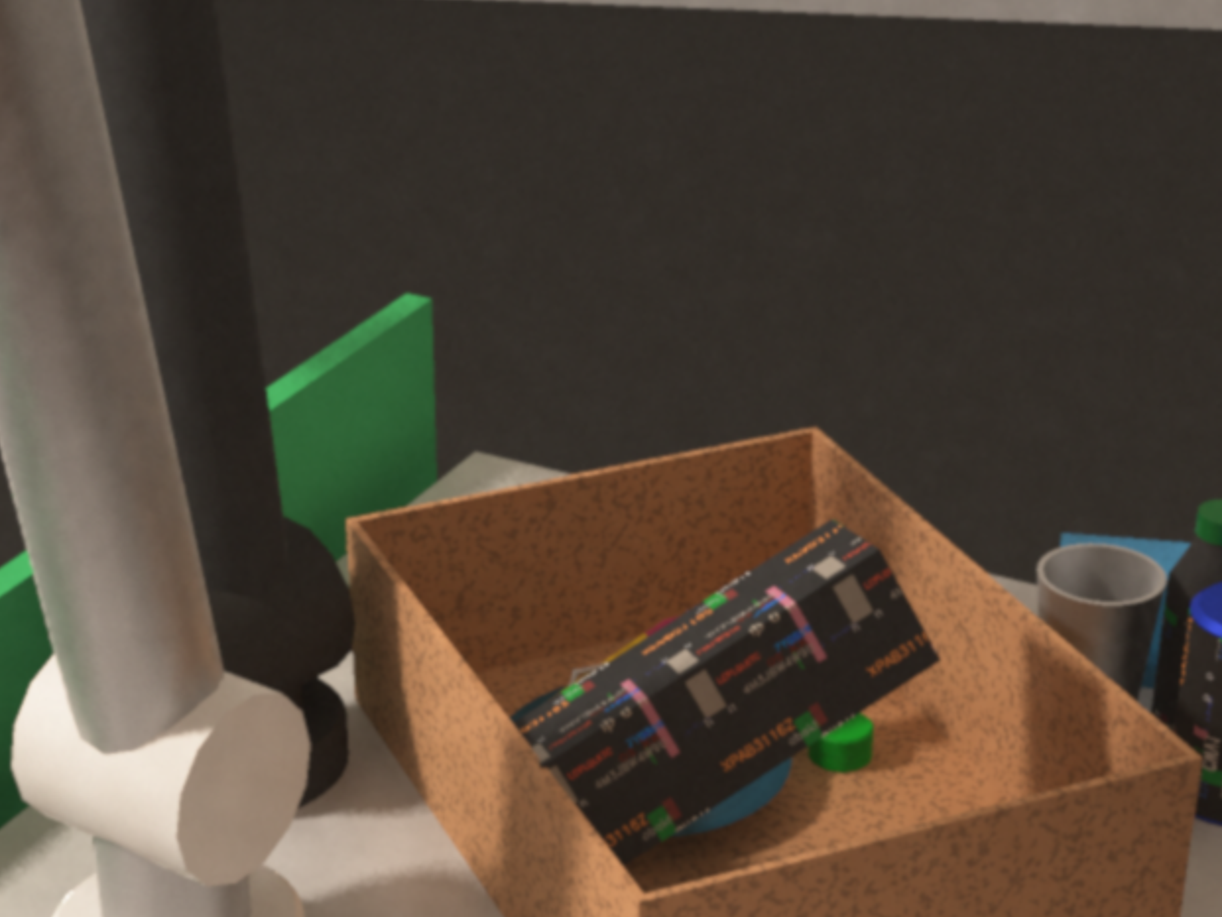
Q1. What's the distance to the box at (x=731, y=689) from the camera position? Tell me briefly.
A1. The depth of the box at (x=731, y=689) is 131 cm.

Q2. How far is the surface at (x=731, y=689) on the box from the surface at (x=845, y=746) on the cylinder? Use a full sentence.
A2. Going straight from the surface at (x=731, y=689) on the box to the surface at (x=845, y=746) on the cylinder covers 20 cm.

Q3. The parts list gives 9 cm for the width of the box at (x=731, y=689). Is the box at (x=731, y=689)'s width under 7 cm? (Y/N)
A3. N

